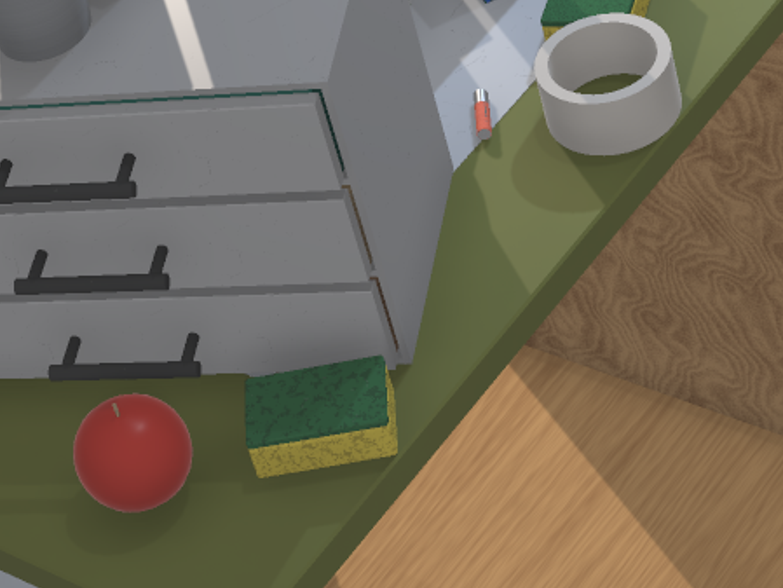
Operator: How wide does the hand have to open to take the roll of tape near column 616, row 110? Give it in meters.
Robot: approx. 0.09 metres
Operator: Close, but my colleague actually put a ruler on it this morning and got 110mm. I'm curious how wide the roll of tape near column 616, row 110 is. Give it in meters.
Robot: 0.11 metres
